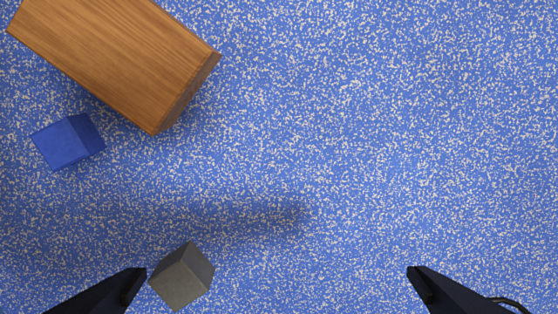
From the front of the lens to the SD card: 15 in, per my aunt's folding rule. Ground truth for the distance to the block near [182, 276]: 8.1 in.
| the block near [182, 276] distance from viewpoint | 8.1 in |
